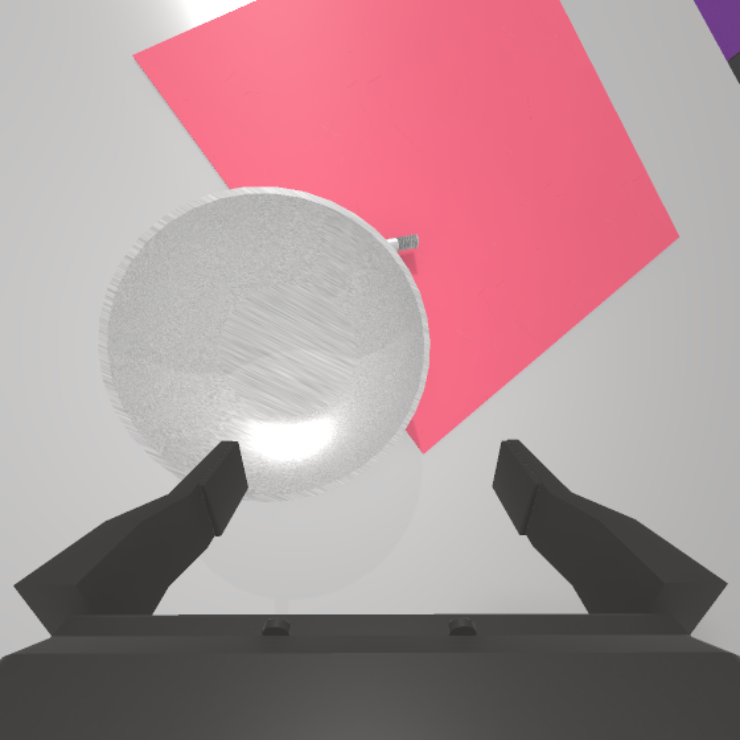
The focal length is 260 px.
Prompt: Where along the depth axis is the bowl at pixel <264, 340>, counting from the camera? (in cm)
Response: 14.6 cm

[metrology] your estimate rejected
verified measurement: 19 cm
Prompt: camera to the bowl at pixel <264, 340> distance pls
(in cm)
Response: 19 cm

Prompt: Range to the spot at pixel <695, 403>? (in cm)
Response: 28.2 cm

